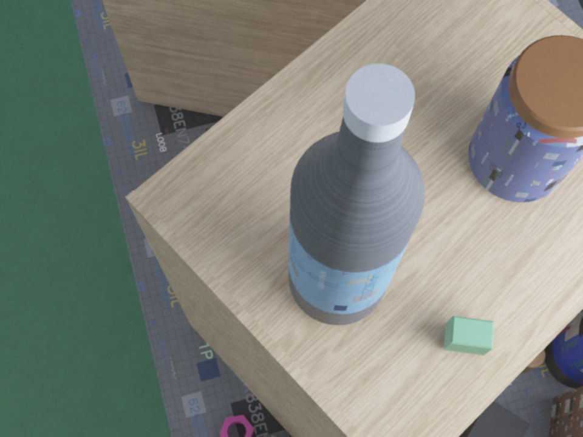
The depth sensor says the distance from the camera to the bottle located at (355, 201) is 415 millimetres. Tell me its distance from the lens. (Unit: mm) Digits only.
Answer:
415
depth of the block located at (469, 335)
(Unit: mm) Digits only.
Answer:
587
